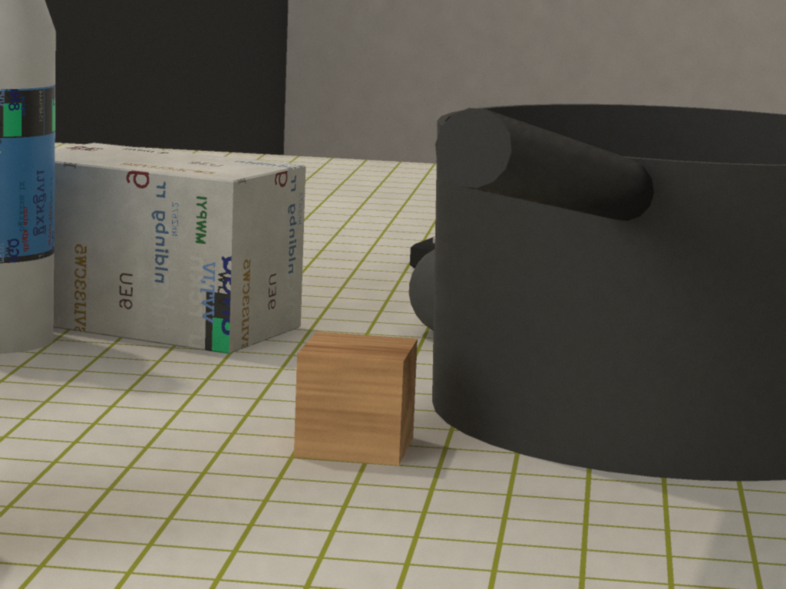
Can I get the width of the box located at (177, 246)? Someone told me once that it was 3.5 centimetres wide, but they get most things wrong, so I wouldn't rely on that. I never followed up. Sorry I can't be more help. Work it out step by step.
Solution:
Distance ≈ 91.5 cm
Endpoints: (55, 237), (302, 263)
Apparent span = sqrt((302 - 55)^2 + (263 - 237)^2) = 248 px
Focal length ≈ 1980 px
Real span = distance * apparent span / focal length = 91.5 * 248 / 1980 = 11.5 cm
